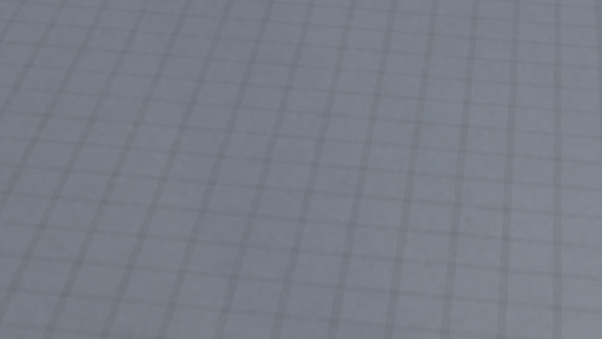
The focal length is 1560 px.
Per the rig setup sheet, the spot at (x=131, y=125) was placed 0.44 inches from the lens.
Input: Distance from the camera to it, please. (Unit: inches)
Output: That 0.44 inches doesn't fit this picture. I'd estimate 39 inches.
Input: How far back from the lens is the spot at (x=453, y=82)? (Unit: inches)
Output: Approximately 41 inches
